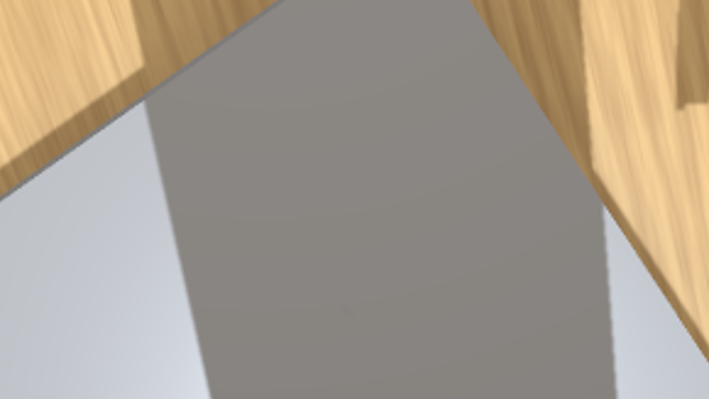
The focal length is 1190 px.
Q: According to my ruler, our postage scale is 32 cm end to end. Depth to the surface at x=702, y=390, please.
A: Approximately 16.9 cm.
